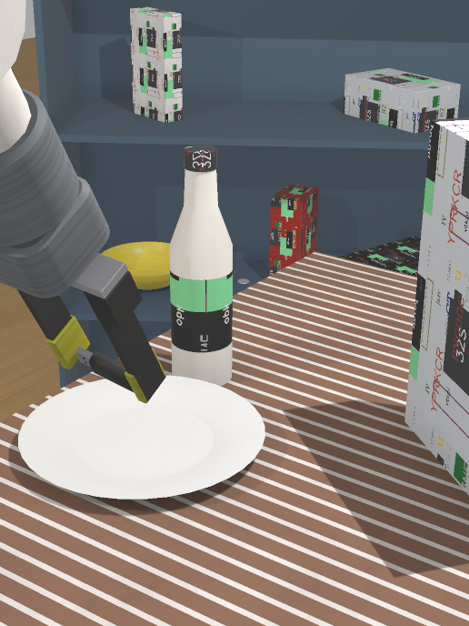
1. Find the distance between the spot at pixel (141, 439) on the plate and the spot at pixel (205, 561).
18.2cm.
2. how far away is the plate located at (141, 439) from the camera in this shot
93.8cm.
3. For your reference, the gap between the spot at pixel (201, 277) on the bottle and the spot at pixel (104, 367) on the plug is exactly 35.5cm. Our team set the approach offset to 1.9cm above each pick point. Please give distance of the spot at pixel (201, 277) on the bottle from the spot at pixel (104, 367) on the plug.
35.5cm.
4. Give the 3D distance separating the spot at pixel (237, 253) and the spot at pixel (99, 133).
46.4cm.
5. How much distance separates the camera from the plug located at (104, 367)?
64.1cm.
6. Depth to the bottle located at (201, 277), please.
98.7cm.
